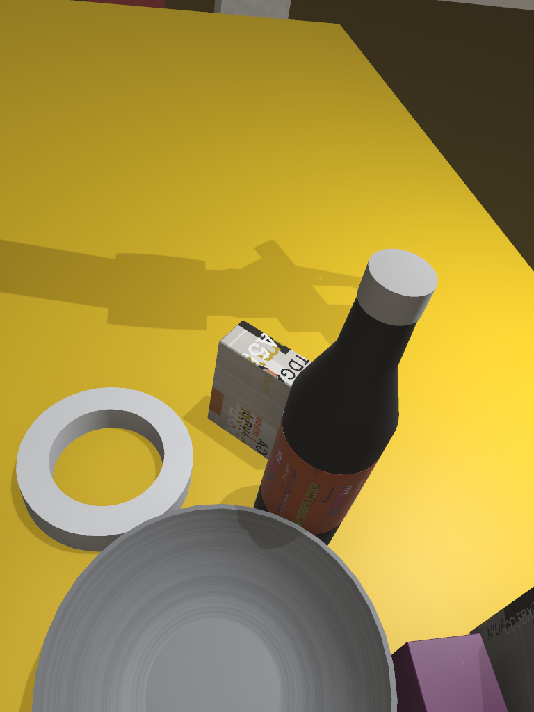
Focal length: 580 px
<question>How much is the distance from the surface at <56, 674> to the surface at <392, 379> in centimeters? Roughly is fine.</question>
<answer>22 cm</answer>
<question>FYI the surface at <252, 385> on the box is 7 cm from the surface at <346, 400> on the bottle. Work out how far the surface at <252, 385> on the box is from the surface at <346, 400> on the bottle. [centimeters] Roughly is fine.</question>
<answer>7 cm</answer>
